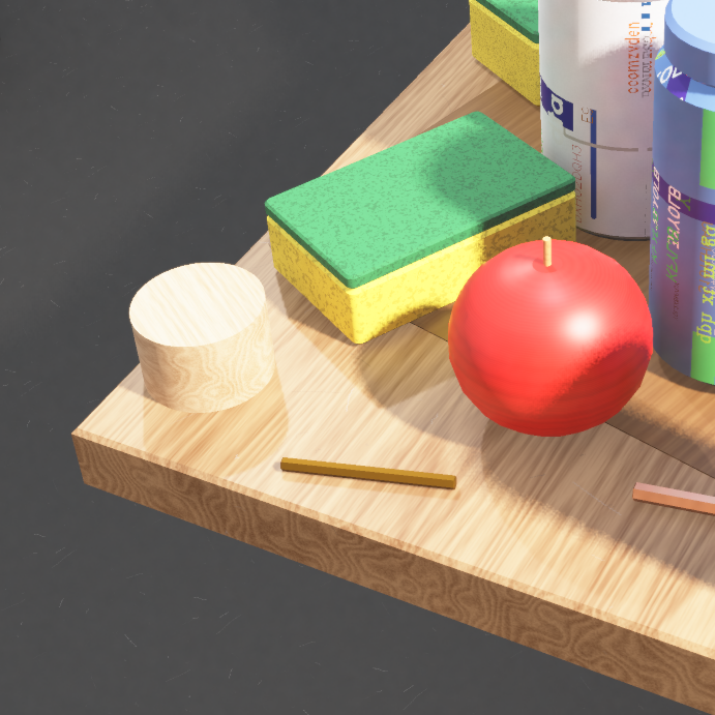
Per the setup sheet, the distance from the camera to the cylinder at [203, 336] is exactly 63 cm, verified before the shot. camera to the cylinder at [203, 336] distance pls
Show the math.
Distance from the camera ~ 63.0 cm (your figure)
So the depth is 63.0 cm.
